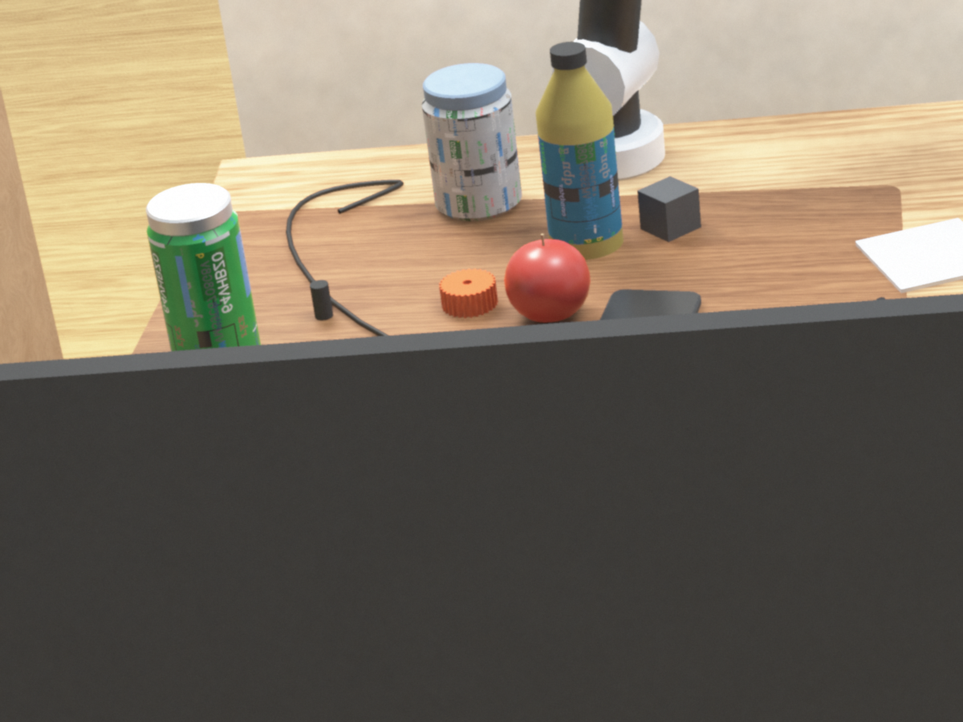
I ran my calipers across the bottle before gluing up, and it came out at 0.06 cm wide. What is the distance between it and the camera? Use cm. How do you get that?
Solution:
0.06 cm can't be right, so I'll go by the picture.
Physical span ~ 6.2 cm
Opposite edges: (540, 154), (614, 147)
Apparent span = sqrt((614 - 540)**2 + (154 - 147)**2) = 74 px
Focal length ~ 2270 px
Depth = focal length * physical span / apparent span = 2270 * 6.2 / 74 = 190.2 cm
